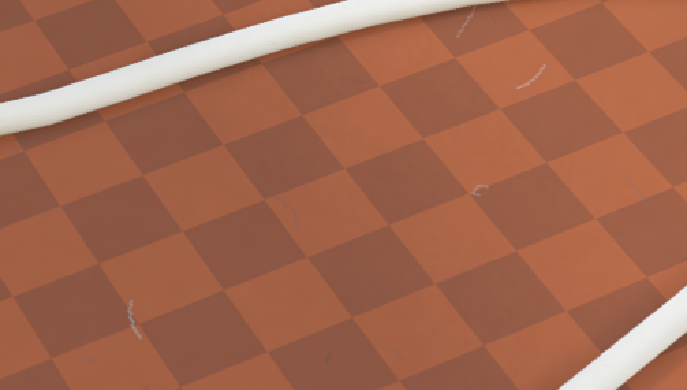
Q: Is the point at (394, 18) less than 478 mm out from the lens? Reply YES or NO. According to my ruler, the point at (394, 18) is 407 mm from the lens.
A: YES
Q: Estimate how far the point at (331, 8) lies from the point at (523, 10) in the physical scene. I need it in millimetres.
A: 31 mm
